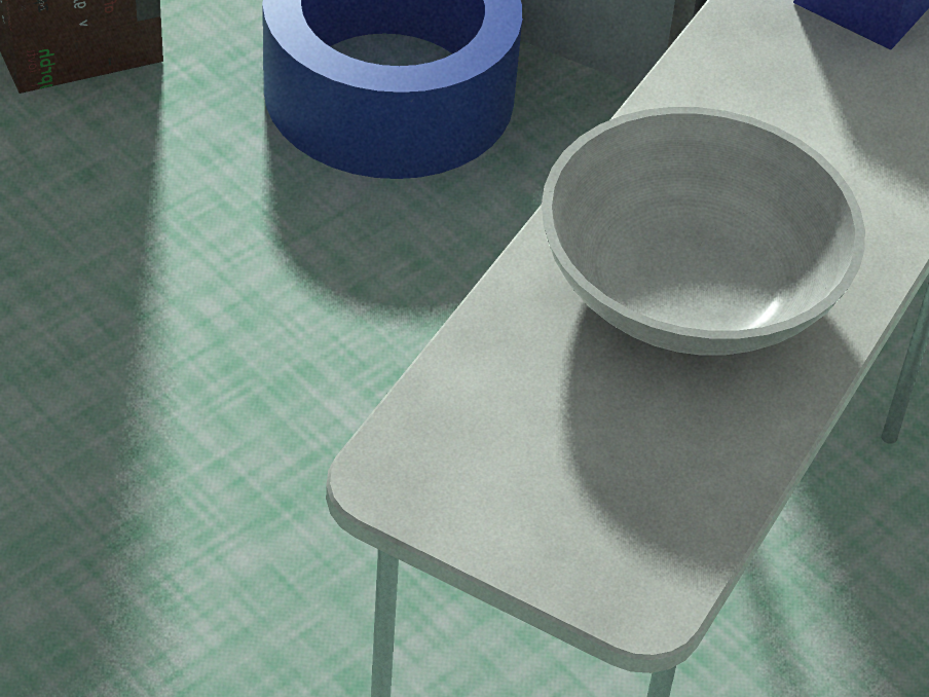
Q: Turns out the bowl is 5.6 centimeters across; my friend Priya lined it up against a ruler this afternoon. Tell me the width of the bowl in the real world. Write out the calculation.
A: Actual size = 5.6 cm (given)
No estimate is needed, so the answer is 5.6 cm.
